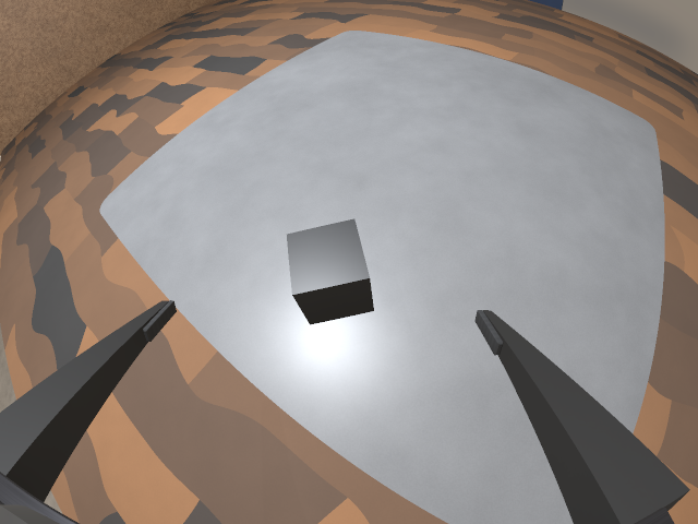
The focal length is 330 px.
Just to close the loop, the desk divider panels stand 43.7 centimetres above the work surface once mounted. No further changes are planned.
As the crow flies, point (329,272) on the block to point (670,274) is 21.7 centimetres.
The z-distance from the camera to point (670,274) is 14 centimetres.
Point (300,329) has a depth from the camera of 15.8 centimetres.
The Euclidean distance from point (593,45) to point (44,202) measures 83.5 centimetres.
